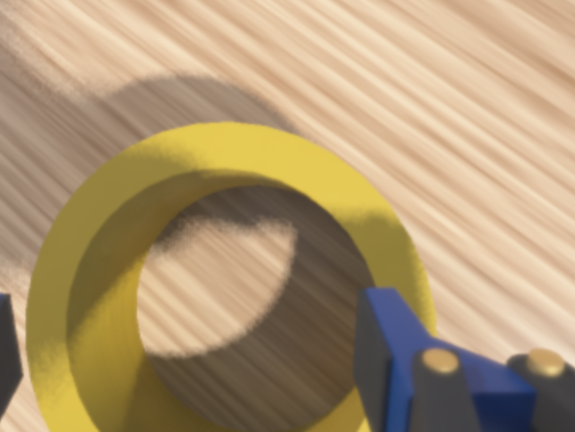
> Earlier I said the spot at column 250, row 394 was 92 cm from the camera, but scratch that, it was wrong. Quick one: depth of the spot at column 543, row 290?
Close to 17.7 cm.
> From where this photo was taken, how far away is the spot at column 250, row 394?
I'd estimate 18.5 cm.
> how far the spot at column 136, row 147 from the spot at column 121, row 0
7.9 cm or so.
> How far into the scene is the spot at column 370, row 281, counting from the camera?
I'd say 18.2 cm.
